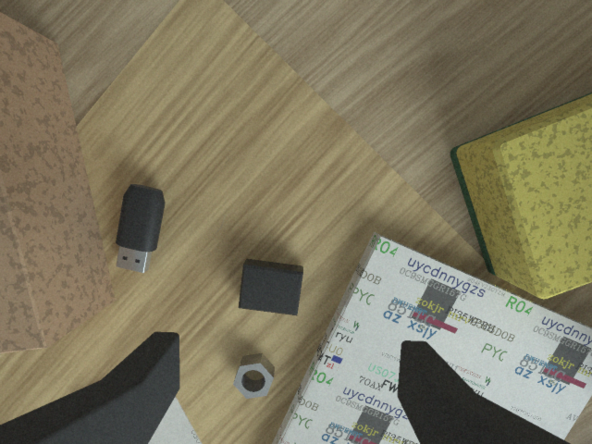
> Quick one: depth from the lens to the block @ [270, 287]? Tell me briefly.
Somewhere near 16.3cm.
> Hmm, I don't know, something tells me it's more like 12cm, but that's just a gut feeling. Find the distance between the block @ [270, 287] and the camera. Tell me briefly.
The depth is 16.3cm.
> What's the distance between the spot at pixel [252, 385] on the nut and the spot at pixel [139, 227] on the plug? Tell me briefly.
~10.5cm
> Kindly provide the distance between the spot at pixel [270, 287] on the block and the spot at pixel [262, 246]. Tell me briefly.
Somewhere around 2.3cm.
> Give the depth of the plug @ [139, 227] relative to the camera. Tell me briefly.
Somewhere near 16cm.
